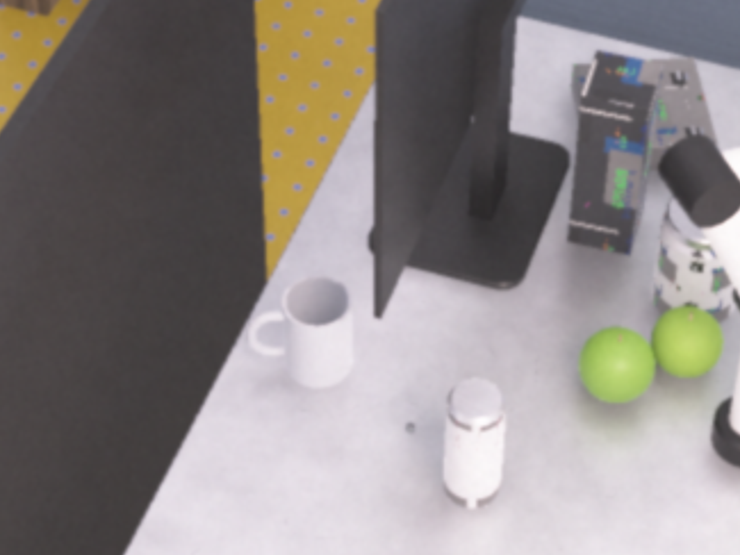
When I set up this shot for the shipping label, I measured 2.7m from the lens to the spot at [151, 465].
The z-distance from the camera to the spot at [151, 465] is 2.7m.
